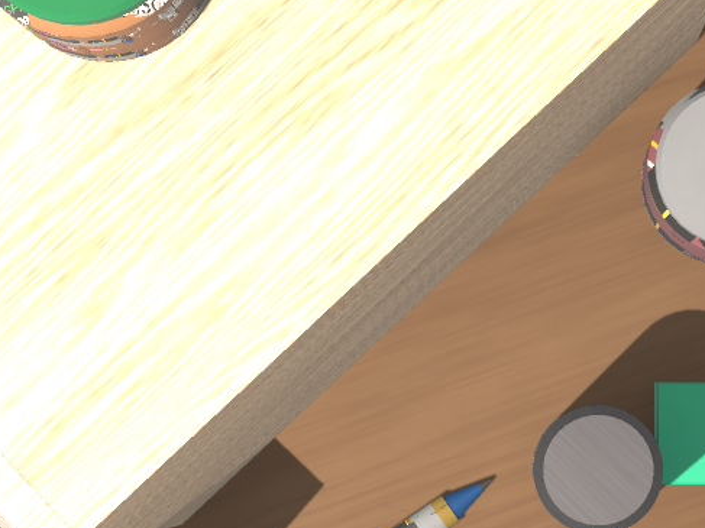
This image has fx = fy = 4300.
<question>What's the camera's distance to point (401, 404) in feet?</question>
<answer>6.2 feet</answer>
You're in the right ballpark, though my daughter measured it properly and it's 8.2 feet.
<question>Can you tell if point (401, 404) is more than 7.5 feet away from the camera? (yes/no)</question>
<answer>yes</answer>
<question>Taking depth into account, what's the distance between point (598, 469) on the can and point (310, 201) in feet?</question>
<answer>1.6 feet</answer>
